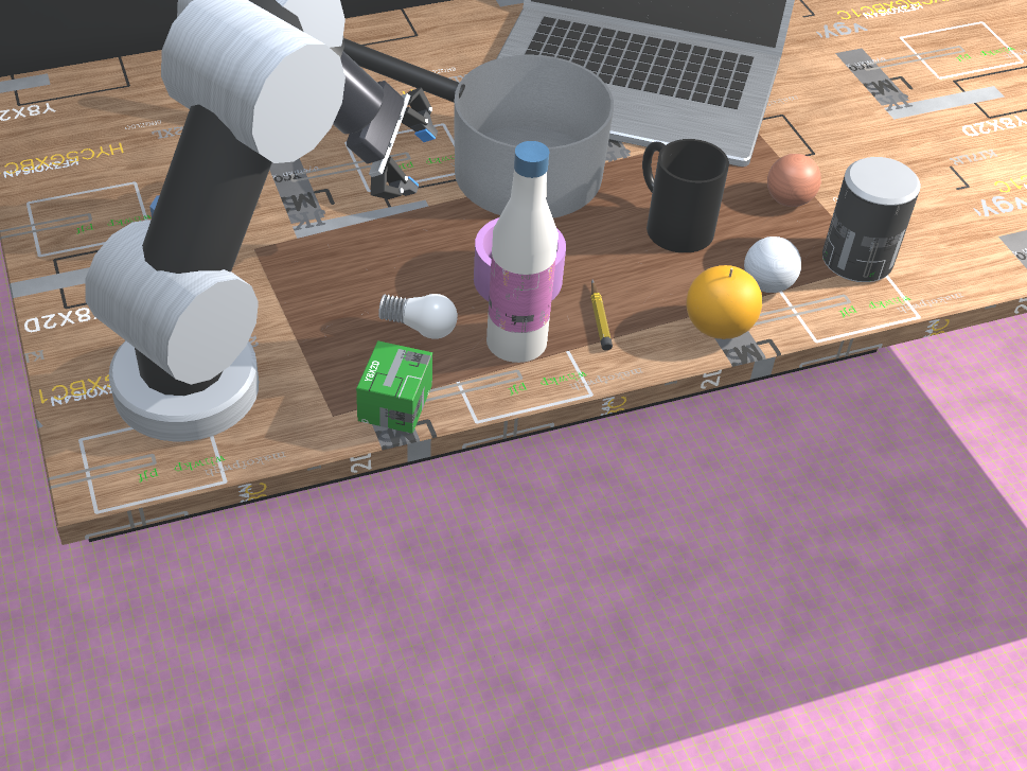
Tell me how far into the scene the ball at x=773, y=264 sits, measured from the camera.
roughly 1.42 m
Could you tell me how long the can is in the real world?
roughly 0.13 m
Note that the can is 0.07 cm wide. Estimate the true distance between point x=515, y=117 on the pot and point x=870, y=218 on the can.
roughly 0.43 m
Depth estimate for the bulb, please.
roughly 1.38 m
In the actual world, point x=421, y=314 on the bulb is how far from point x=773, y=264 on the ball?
roughly 0.36 m
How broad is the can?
Roughly 0.07 m. The 0.07 cm figure must have the wrong number or unit.
